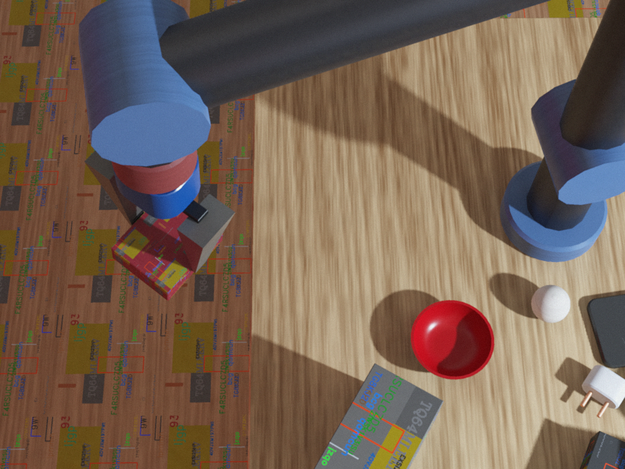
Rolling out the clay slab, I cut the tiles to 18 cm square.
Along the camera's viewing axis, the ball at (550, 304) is 103 cm out.
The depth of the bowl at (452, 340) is 105 cm.
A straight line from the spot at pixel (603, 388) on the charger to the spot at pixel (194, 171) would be 48 cm long.
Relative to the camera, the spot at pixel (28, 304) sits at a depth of 174 cm.
